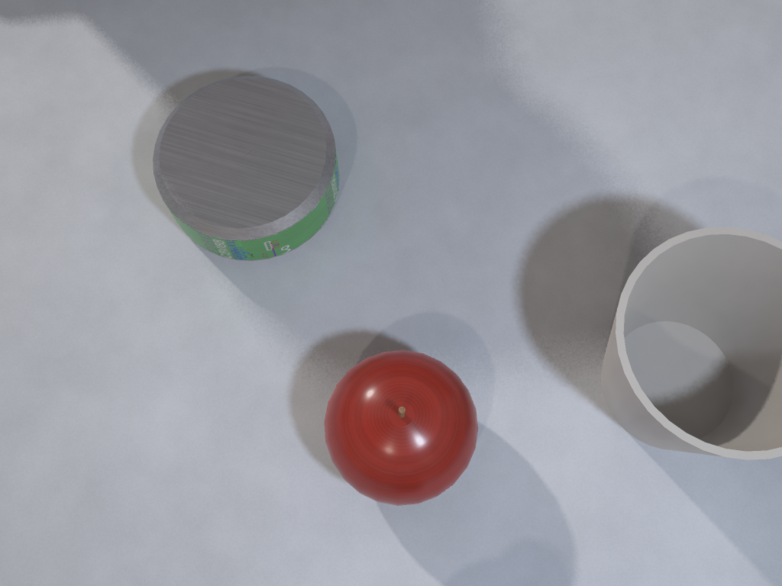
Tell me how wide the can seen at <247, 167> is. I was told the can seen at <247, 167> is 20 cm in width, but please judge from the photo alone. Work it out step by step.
Depth ≈ 37.7 cm
Edge pixels: (168, 208), (330, 127)
Apparent span = √((330 - 168)² + (208 - 127)²) = 181 px
Focal length ≈ 820 px
Real span = depth · apparent span / focal length = 37.7 · 181 / 820 = 8.3 cm
